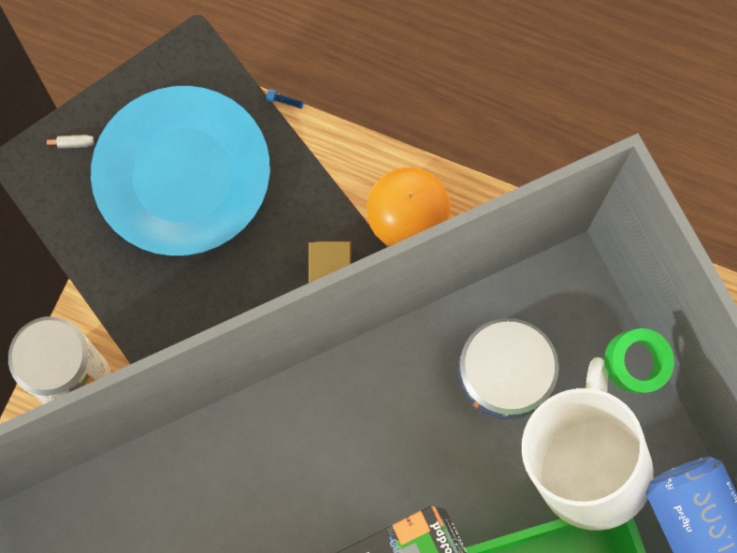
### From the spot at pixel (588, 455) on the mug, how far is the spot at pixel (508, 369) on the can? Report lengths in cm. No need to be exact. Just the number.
11

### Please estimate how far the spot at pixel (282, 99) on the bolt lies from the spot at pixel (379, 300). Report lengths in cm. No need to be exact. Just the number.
25

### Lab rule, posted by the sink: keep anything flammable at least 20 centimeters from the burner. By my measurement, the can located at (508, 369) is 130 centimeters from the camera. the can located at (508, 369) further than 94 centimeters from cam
yes

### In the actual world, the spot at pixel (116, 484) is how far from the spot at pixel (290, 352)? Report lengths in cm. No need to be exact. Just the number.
22

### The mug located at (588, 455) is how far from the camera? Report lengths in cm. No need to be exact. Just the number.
123

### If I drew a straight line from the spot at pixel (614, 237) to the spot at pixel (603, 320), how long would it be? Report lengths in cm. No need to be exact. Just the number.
9

